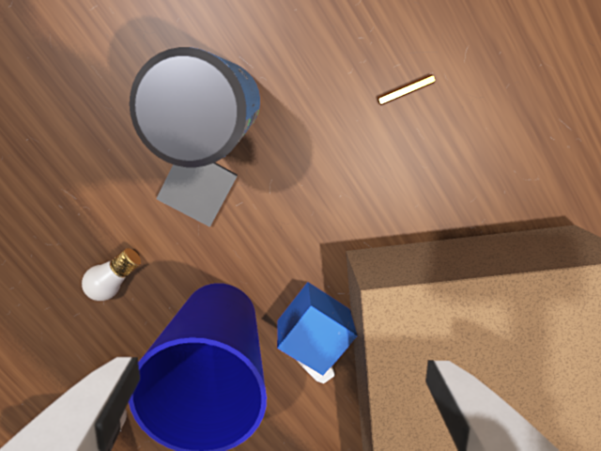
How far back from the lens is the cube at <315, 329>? 33.7 cm
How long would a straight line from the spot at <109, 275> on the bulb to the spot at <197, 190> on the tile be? 9.4 cm
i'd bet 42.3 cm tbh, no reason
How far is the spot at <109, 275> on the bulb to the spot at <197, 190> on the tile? 9.4 cm
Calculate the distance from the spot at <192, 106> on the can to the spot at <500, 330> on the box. 24.3 cm
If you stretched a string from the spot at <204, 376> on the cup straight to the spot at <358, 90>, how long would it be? 24.5 cm
